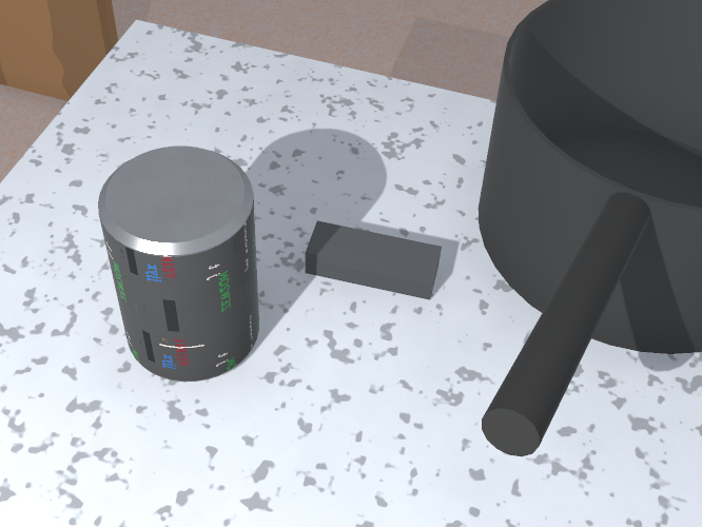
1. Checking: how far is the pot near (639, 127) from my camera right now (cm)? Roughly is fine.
65
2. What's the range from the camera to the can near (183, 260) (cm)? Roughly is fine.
42
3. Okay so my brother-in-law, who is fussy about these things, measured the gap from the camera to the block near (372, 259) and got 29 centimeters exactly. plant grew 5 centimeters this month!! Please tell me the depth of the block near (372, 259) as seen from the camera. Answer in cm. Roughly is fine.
29
